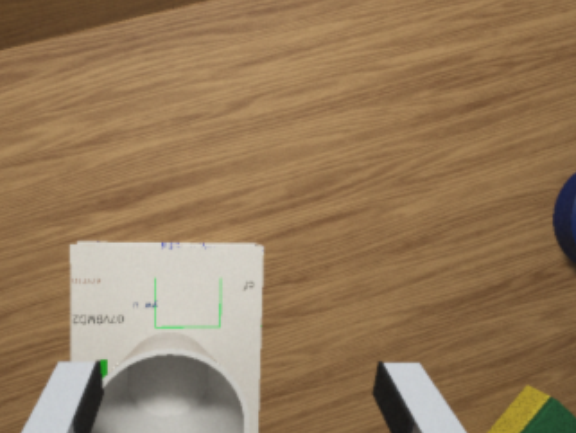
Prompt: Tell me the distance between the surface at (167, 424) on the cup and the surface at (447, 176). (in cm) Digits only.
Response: 28.4

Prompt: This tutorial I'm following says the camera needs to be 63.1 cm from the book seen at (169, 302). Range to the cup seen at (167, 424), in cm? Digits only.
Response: 28.4

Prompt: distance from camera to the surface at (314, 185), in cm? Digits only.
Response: 34.5

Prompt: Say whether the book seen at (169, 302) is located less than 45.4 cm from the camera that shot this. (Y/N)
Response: Y

